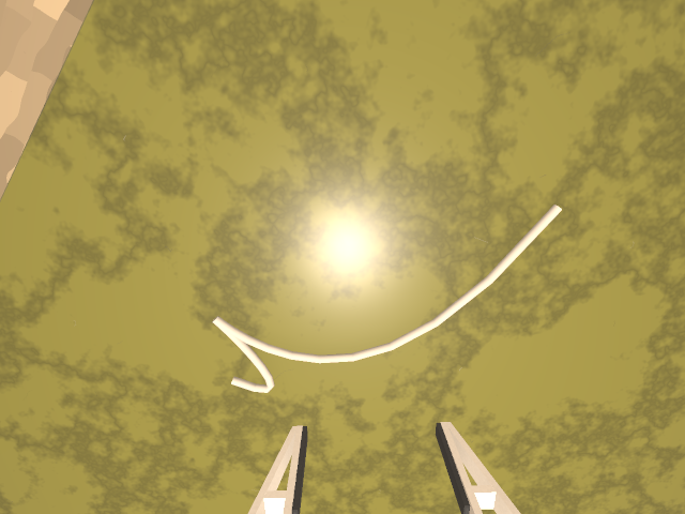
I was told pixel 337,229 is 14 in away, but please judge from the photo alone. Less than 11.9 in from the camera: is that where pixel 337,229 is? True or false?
true
